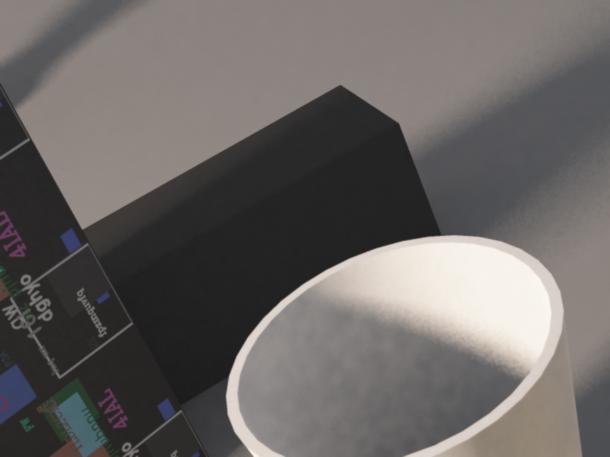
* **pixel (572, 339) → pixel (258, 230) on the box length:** 11.5 cm
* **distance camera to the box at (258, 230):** 45.6 cm
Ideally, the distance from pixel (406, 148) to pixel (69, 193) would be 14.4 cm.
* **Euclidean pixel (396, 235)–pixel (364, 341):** 12.8 cm
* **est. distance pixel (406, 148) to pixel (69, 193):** 24 cm
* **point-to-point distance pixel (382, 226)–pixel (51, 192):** 14.4 cm
